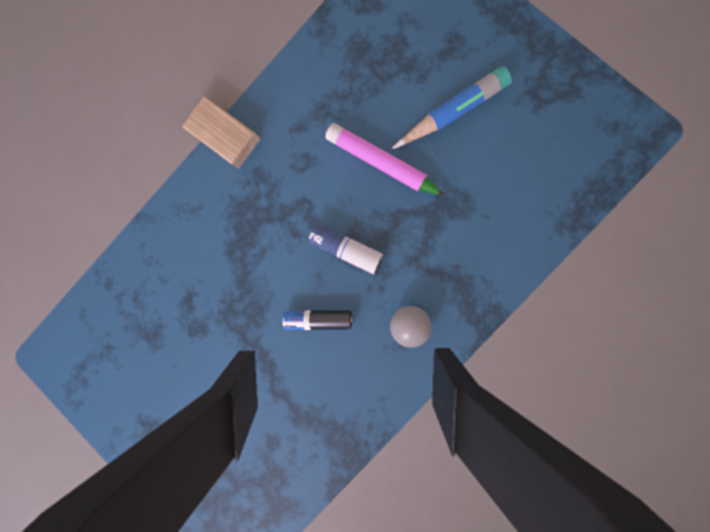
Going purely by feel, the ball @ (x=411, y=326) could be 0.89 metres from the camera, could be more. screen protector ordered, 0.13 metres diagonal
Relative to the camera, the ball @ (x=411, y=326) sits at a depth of 0.373 metres.
